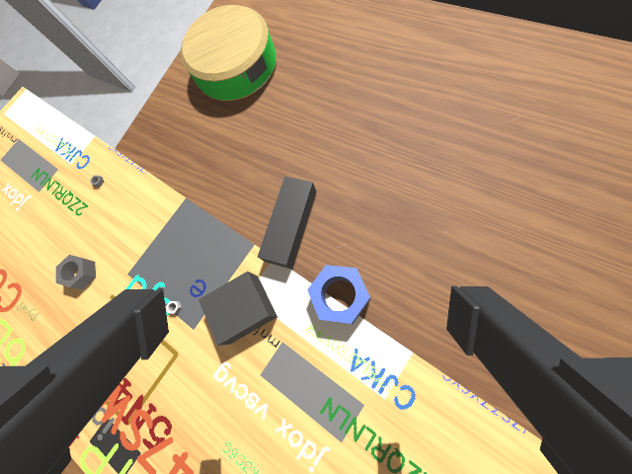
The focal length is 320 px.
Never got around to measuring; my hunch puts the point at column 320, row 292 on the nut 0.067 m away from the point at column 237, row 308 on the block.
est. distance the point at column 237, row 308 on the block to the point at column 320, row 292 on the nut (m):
0.061
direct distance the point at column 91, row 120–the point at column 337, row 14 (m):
1.683
